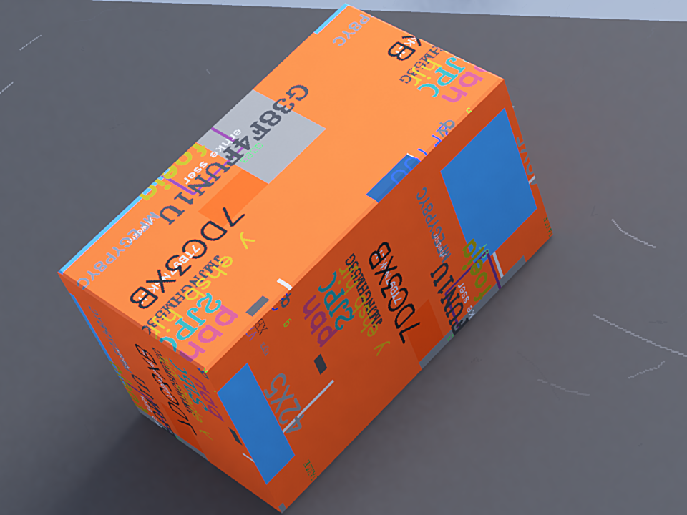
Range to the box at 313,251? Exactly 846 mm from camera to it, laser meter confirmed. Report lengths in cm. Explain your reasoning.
Distance from the camera ≈ 84.6 cm (given)
Answer: 84.6 cm
